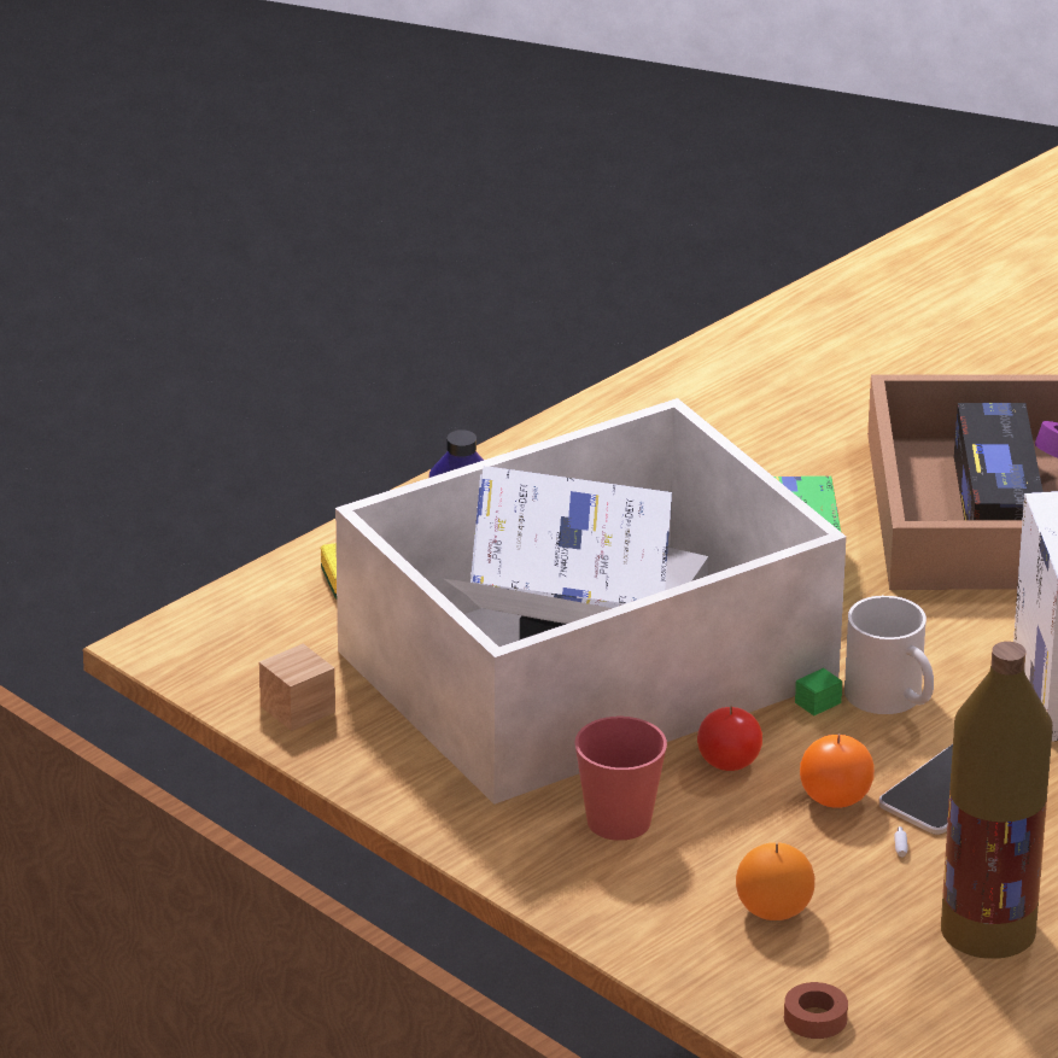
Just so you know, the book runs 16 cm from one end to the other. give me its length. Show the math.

True size = 16.0 cm (given)
So the length is 16.0 cm.
